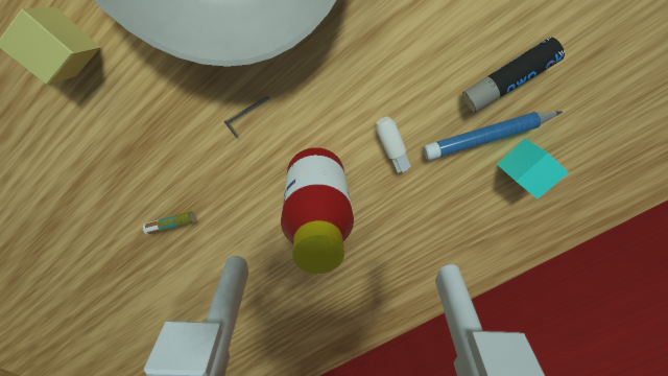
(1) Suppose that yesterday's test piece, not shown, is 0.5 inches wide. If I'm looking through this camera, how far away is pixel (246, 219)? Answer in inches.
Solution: 11.3 inches
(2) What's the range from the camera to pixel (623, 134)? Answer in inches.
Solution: 10.6 inches
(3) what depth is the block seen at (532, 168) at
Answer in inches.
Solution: 9.6 inches
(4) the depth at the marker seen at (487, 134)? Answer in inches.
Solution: 9.7 inches
